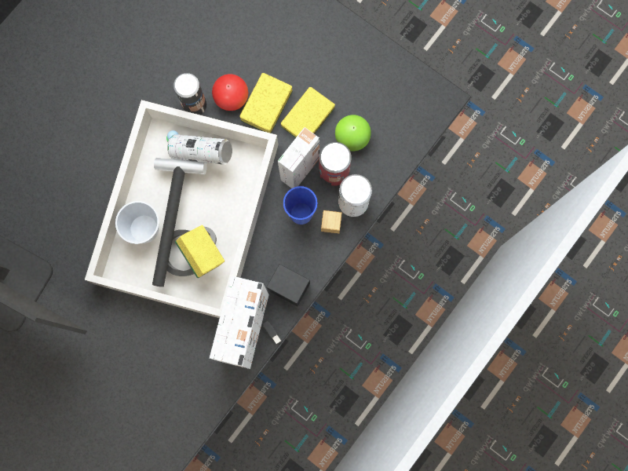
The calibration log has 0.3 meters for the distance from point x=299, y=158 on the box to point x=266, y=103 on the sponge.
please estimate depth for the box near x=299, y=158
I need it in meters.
2.4
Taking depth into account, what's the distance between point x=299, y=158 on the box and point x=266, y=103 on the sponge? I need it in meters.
0.3
